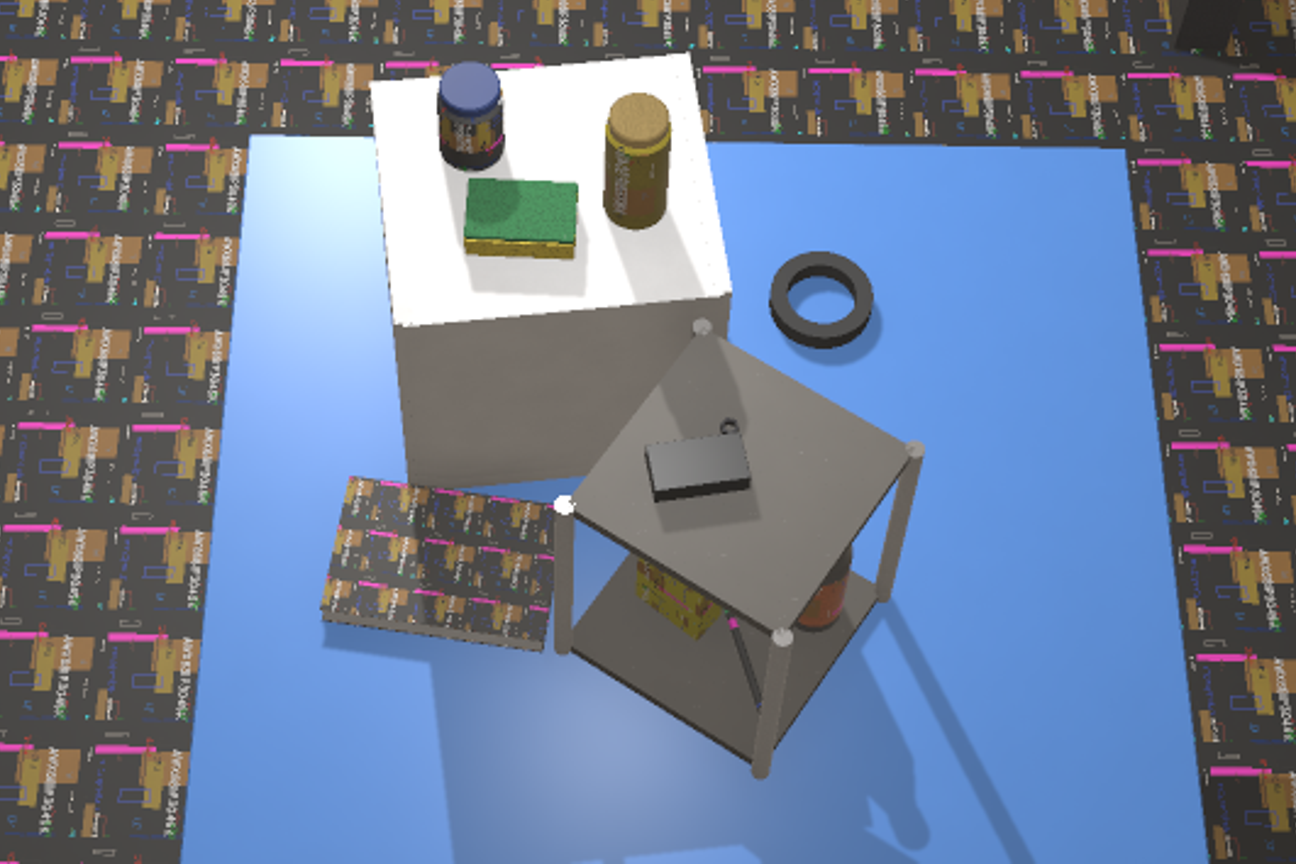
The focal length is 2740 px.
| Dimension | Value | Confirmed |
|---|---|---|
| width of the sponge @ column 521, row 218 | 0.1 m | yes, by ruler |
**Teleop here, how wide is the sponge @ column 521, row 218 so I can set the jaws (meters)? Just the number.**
0.1

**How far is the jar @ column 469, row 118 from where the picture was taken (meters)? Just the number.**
2.5

